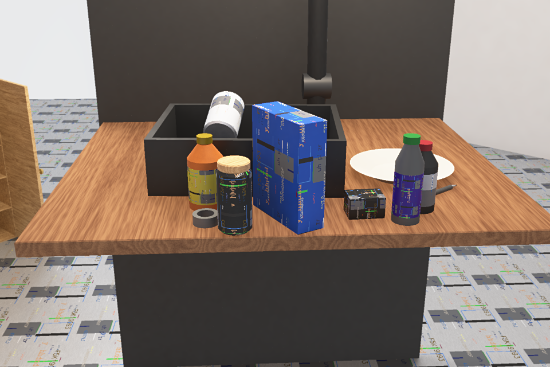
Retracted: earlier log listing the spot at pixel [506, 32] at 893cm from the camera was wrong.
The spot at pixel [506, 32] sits 411cm from the camera.
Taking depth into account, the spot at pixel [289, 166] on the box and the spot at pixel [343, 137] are 21cm apart.
